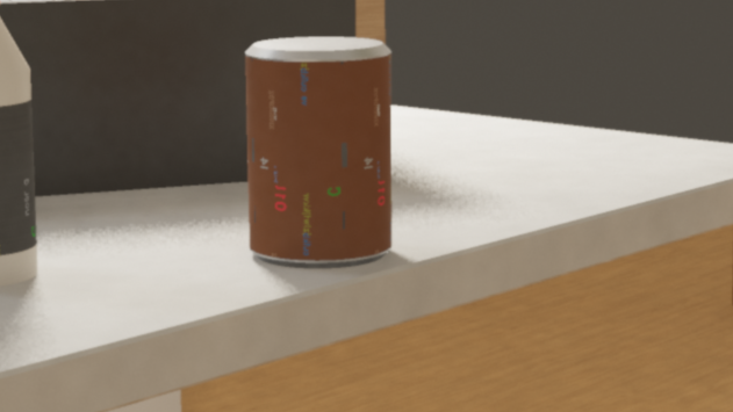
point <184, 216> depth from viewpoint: 1.03 metres
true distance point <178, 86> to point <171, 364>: 0.35 metres
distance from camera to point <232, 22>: 1.12 metres
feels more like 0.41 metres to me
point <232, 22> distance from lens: 1.12 metres
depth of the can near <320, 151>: 0.89 metres
